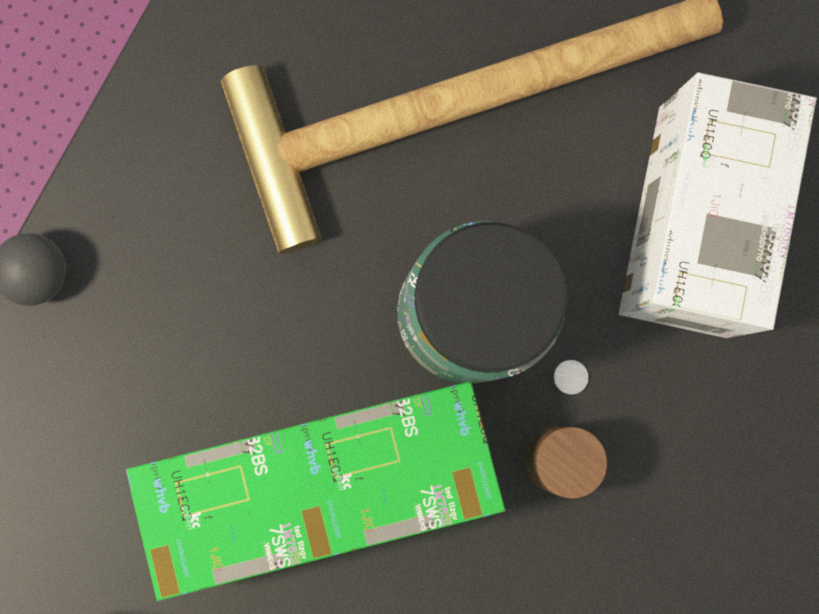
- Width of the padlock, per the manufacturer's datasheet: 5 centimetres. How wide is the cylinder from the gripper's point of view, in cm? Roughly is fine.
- Approximately 5 centimetres
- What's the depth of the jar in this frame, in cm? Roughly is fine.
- Approximately 61 centimetres
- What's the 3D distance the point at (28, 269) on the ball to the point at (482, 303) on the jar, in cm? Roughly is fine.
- Approximately 26 centimetres
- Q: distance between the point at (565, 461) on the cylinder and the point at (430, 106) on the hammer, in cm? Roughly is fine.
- Approximately 22 centimetres
